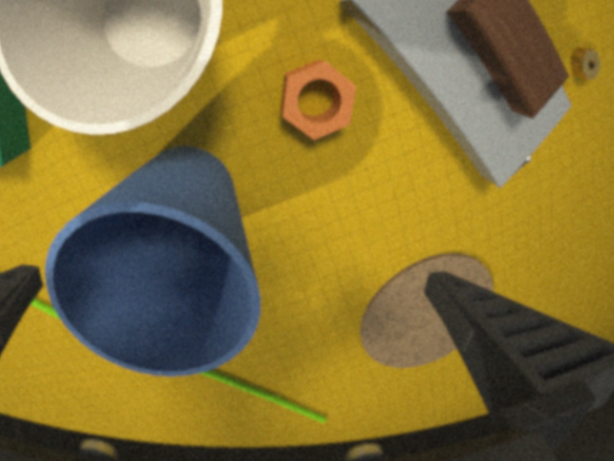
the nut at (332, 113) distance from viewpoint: 7 inches
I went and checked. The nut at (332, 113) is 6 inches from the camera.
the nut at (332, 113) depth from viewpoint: 6 inches
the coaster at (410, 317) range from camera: 8.8 inches
